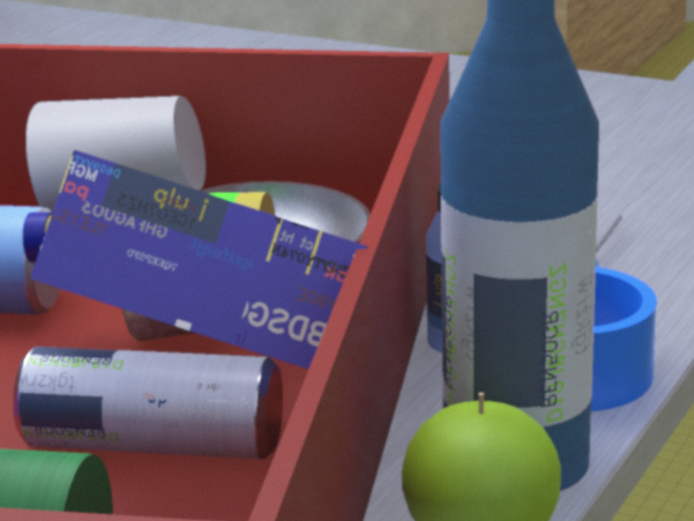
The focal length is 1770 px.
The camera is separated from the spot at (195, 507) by 88.4 cm.
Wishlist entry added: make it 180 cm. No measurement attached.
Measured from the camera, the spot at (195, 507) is 88.4 cm away.
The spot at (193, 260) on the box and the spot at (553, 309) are 17.9 cm apart.
